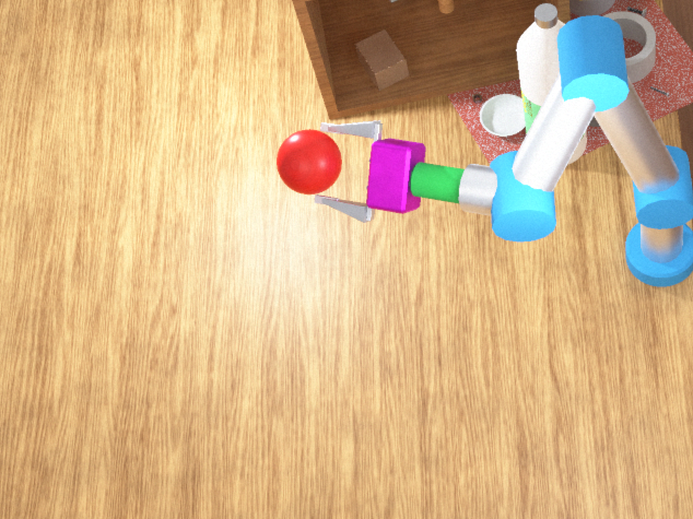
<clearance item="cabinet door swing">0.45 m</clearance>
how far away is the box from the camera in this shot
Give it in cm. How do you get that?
Real size ≈ 6.0 cm
Opposite edges: (365, 69), (399, 50)
Size in the image = √((399 − 365)² + (69 − 50)²) = 39 px
Focal length ≈ 1540 px
Depth = focal length × real size ÷ size in the image = 1540 × 6.0 ÷ 39 = 236.9 cm
